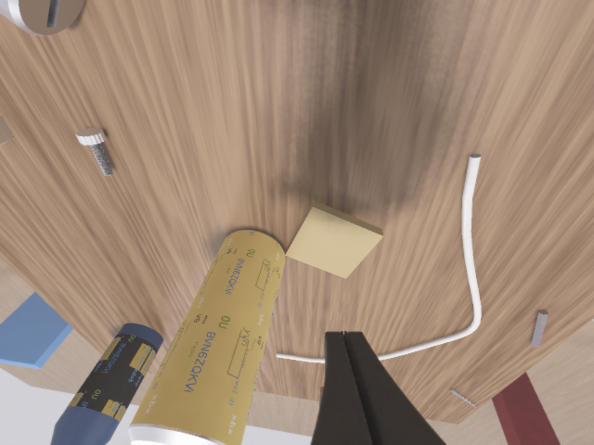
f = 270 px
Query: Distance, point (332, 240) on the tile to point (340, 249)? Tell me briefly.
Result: About 1.1 cm.
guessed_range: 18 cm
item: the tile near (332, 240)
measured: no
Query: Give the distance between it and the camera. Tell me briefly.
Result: The depth is 19.7 cm.
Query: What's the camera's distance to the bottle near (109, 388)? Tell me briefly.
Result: About 29.4 cm.
